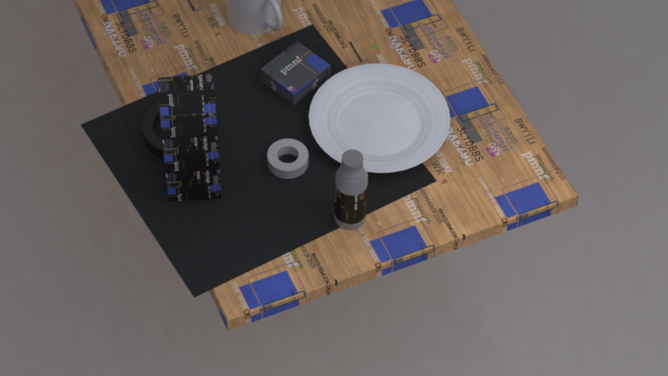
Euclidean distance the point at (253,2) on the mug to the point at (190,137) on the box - 0.34 meters
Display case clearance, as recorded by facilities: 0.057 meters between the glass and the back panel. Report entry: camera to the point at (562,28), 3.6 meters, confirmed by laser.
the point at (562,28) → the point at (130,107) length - 1.26 meters
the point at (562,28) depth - 3.6 meters
